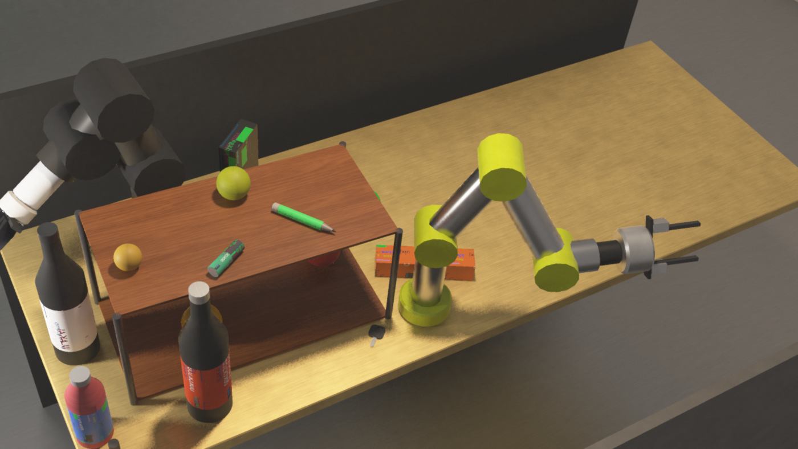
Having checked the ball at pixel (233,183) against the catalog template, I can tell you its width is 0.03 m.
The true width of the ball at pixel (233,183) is 0.03 m.
